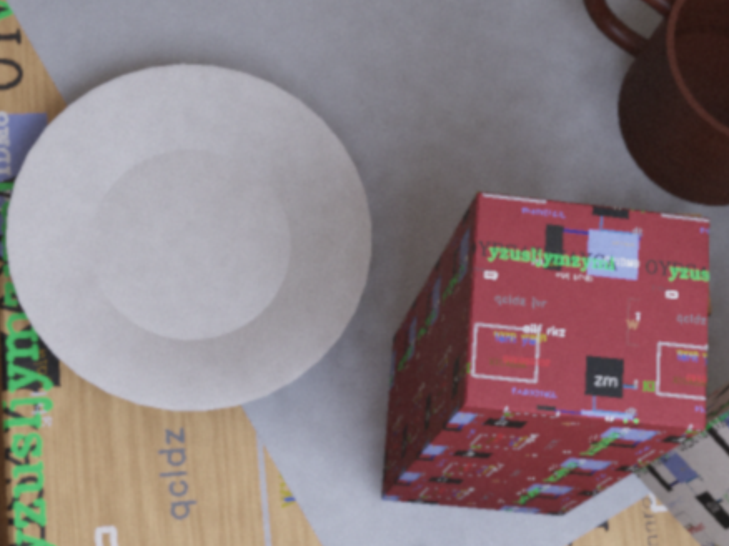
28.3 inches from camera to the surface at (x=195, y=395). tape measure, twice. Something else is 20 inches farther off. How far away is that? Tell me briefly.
That would be 48.3 inches.
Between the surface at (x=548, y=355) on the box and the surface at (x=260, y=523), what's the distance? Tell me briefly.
Straight line: 8.6 inches.
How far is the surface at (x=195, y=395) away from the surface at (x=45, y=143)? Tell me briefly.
4.8 inches
